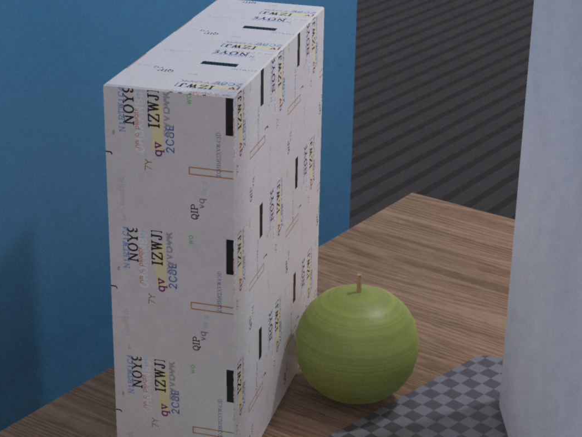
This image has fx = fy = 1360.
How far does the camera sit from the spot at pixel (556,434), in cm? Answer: 58.6 cm
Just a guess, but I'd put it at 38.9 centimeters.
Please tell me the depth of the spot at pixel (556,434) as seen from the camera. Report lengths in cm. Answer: 58.6 cm
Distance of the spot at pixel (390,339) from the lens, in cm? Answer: 70.3 cm
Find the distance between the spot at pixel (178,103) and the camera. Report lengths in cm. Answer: 58.8 cm
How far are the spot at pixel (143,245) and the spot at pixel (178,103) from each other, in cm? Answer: 7.1 cm
